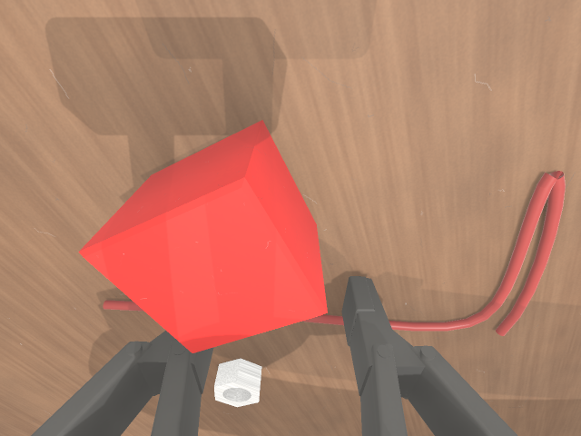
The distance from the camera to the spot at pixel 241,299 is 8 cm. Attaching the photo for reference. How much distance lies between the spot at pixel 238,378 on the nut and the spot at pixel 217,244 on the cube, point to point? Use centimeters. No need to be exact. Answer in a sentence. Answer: I get 13 cm.
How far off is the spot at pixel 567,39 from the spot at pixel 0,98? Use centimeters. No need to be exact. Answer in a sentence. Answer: It comes to 18 cm.
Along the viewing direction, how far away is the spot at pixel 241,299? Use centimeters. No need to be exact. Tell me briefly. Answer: From what you told me, 8 cm.
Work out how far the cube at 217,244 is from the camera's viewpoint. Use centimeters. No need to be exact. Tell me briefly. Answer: 7 cm.
